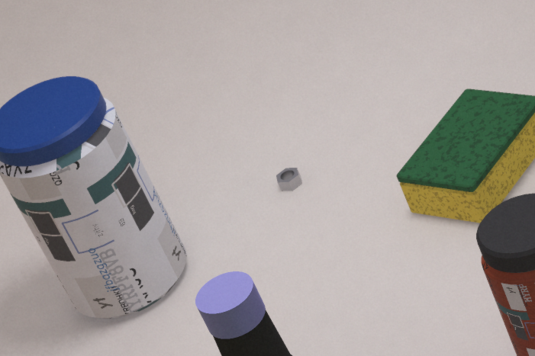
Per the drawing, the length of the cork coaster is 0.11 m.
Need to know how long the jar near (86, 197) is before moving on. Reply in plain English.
The span of the jar near (86, 197) along its longest direction is 0.17 m.

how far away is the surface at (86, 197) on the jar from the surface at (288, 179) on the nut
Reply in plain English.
The 3D distance between the surface at (288, 179) on the nut and the surface at (86, 197) on the jar comes to 0.17 m.

